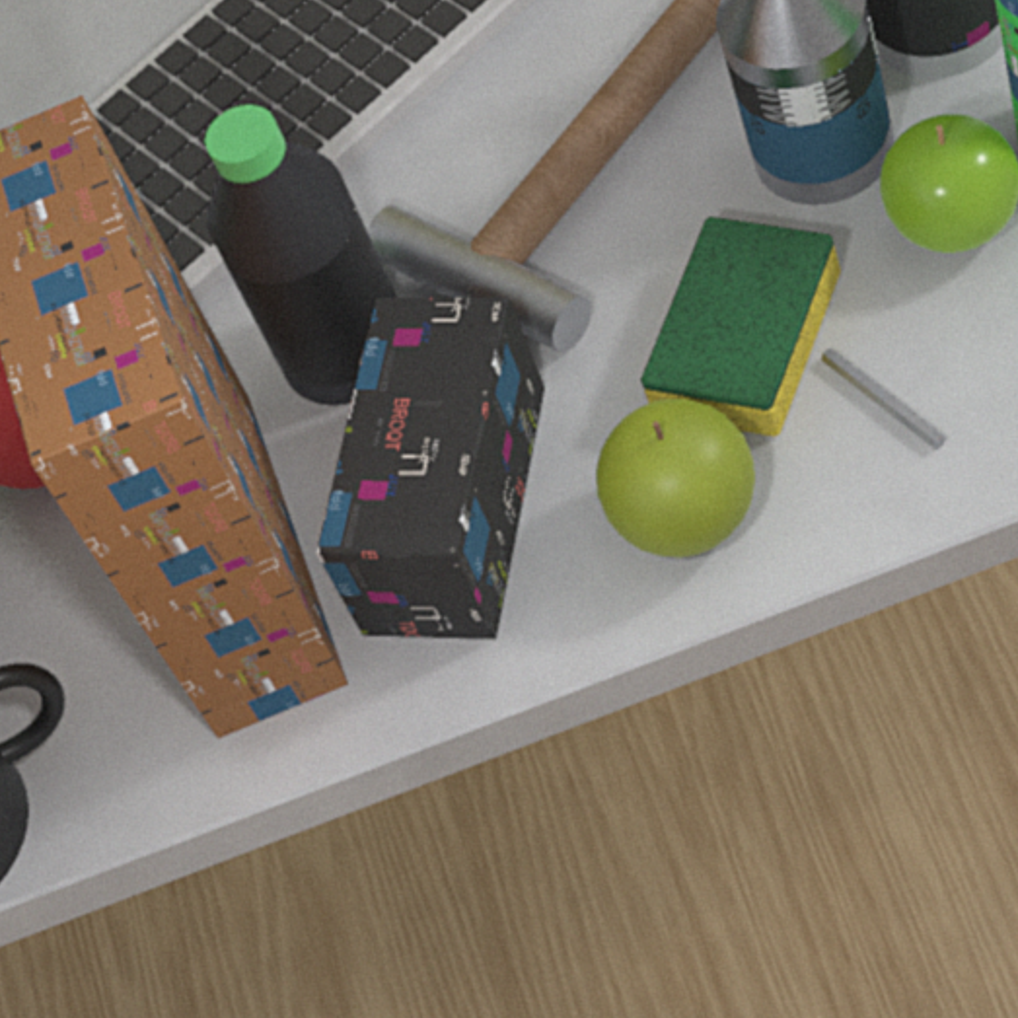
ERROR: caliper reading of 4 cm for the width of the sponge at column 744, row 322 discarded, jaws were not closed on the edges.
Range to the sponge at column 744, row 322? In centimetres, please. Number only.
127
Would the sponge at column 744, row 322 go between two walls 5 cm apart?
nope
